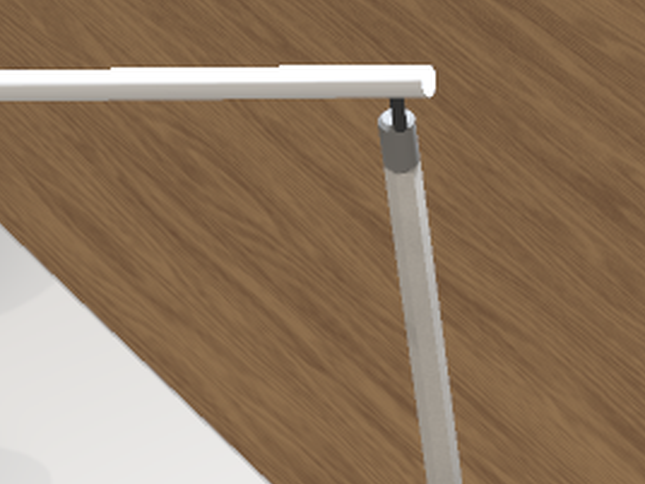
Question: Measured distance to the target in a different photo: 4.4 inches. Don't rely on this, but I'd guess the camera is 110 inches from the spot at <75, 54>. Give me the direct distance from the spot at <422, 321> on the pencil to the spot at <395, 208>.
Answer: 1.3 inches

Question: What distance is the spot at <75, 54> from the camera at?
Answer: 106.8 inches

